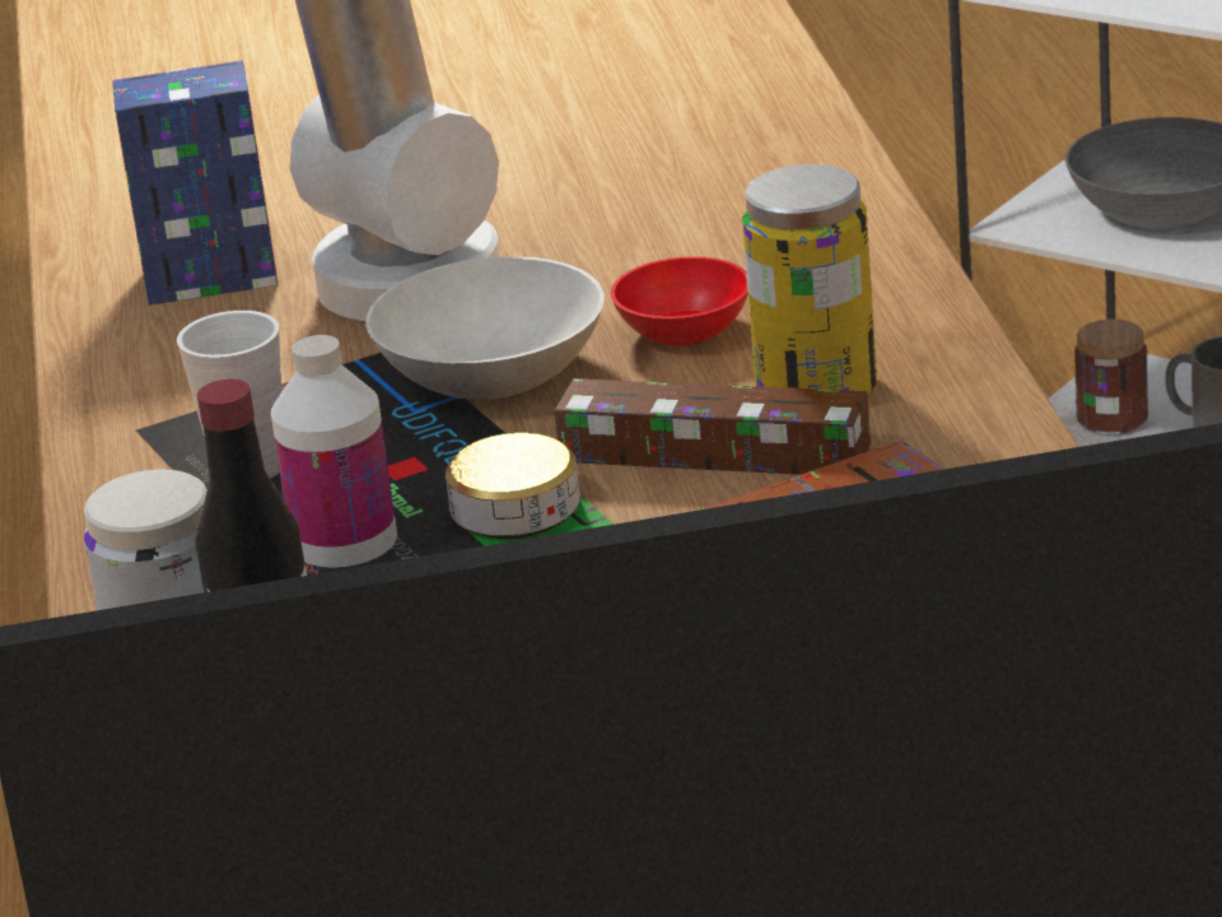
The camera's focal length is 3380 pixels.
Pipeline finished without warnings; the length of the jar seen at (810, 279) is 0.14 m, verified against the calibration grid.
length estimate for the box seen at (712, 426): 0.2 m
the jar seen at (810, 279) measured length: 0.14 m
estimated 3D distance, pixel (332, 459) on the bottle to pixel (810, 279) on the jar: 0.33 m
